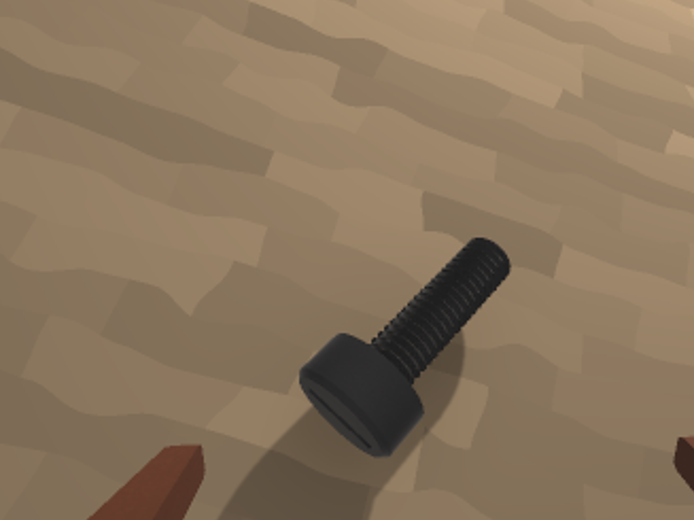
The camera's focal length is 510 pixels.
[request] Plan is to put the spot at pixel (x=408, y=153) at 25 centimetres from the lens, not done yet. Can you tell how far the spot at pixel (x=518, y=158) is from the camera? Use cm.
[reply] 24 centimetres.
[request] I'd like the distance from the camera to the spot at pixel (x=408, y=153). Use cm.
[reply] 23 centimetres.
